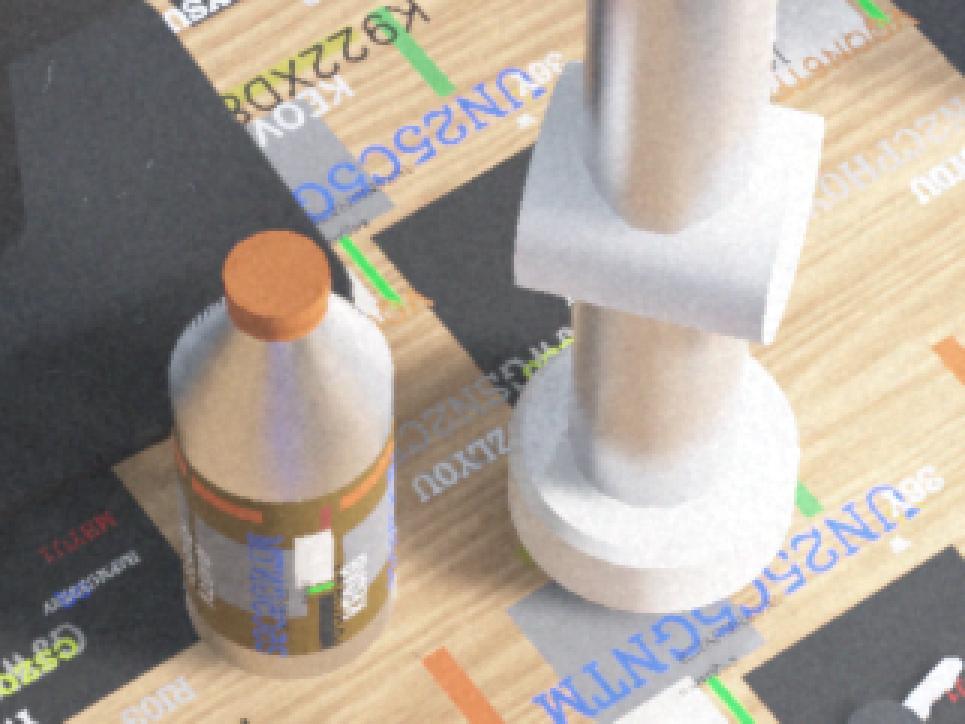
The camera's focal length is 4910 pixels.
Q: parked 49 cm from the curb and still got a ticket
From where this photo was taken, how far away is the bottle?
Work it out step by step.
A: Actual span ≈ 6.4 cm
Edge pixels: (175, 455), (392, 455)
Apparent span = 392 − 175 = 217 px
Distance from the camera = focal length × actual span ÷ apparent span = 4910 × 6.4 ÷ 217 = 144.8 cm
